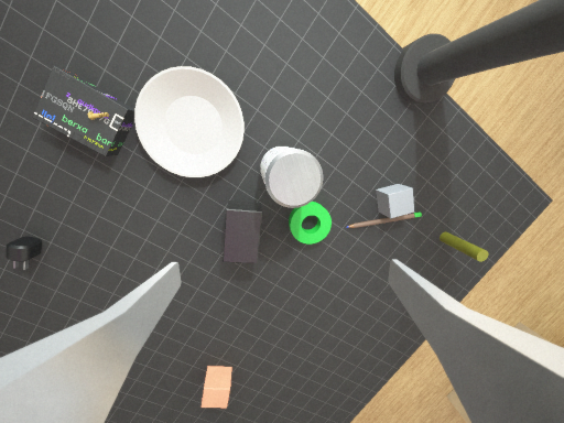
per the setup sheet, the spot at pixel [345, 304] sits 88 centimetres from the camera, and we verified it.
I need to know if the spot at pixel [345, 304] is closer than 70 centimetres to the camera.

no

